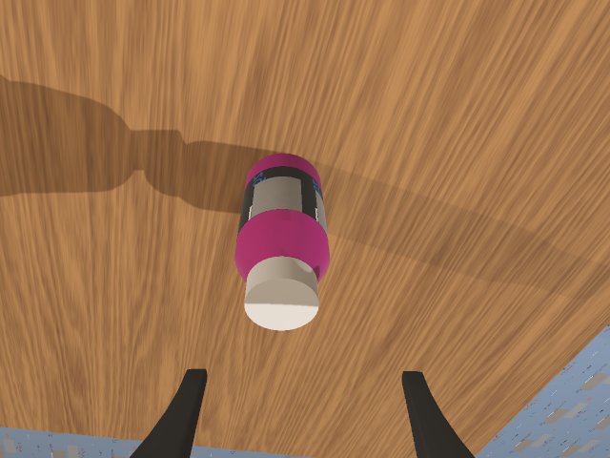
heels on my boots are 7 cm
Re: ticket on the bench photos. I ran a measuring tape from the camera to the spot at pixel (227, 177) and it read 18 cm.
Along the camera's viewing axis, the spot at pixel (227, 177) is 18 cm out.
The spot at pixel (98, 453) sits 134 cm from the camera.
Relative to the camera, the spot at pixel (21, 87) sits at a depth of 16 cm.
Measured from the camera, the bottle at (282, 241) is 13 cm away.
